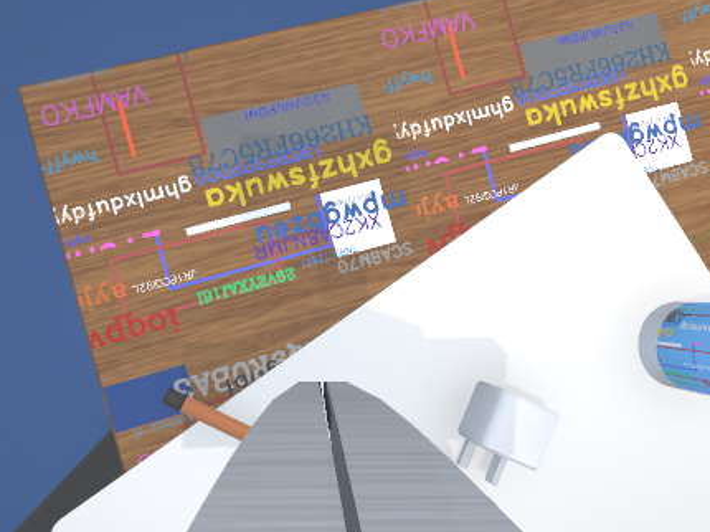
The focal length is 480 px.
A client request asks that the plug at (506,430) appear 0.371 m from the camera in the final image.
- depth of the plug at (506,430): 0.298 m
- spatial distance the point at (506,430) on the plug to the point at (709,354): 0.127 m
